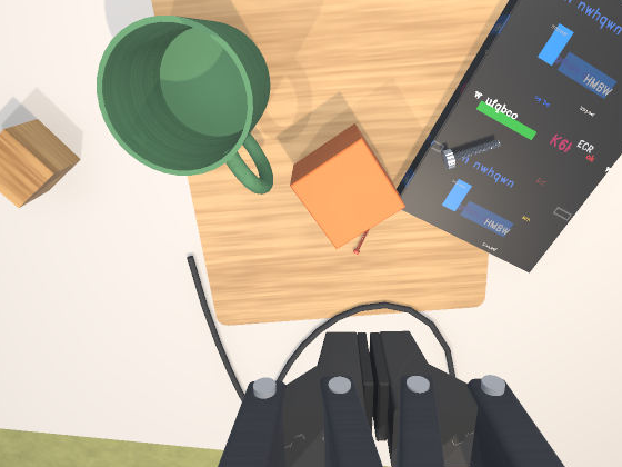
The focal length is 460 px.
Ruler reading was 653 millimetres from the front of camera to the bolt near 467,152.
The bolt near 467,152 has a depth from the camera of 653 millimetres.
